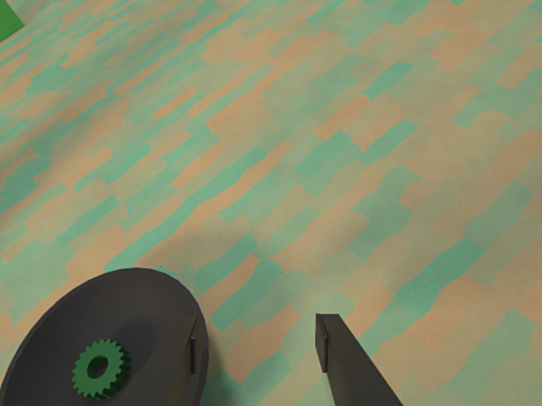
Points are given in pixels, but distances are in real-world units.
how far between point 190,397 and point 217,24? about 0.28 m
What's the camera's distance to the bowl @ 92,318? about 0.199 m
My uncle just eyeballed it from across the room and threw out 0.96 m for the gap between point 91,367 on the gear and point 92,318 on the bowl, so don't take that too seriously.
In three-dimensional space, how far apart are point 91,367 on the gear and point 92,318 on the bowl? about 0.023 m
